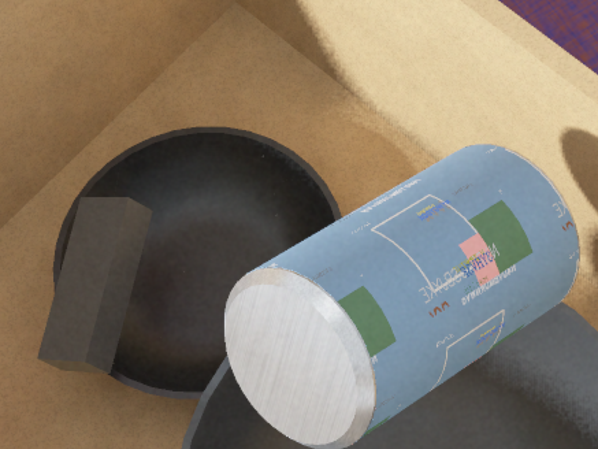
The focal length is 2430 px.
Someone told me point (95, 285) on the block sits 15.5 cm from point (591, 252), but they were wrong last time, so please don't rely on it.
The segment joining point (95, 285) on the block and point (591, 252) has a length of 19.9 cm.
